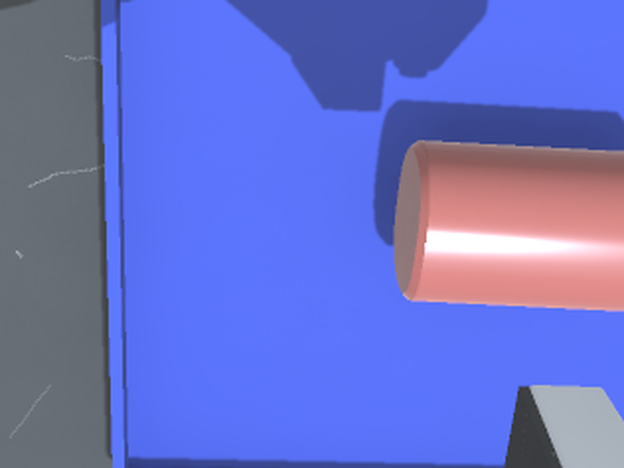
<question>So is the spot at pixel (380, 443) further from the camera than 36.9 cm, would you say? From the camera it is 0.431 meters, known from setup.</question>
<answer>yes</answer>
